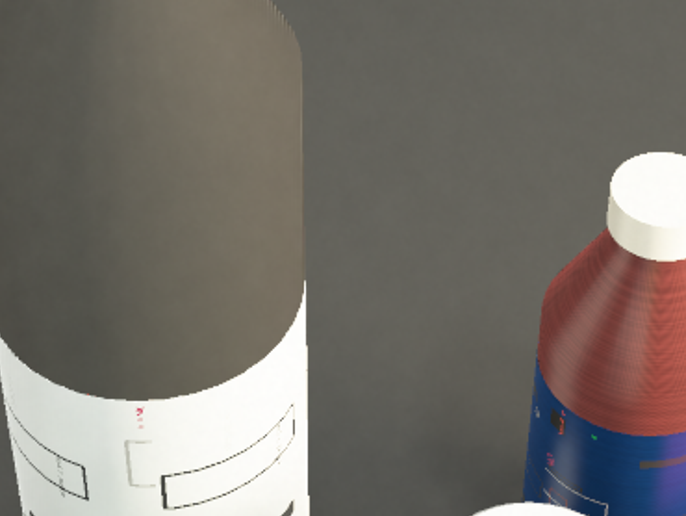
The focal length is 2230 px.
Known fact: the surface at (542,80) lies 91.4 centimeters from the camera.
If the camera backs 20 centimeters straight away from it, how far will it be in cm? It works out to 111.4 centimeters.
